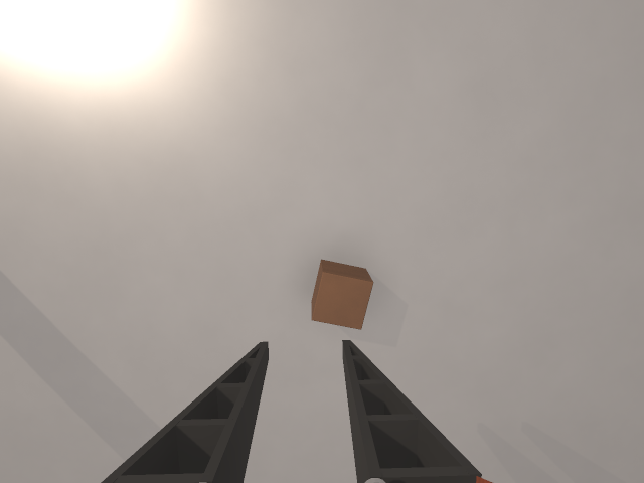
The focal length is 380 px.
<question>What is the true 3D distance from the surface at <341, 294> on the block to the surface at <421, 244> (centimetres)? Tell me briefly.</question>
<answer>Around 9.6 centimeters, point to point.</answer>
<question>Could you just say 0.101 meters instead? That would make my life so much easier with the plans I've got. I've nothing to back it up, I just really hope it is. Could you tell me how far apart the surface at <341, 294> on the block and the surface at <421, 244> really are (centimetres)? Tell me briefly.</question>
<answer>Somewhere around 9.6 centimeters.</answer>
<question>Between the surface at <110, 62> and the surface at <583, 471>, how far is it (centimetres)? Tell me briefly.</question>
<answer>62.3 centimeters</answer>
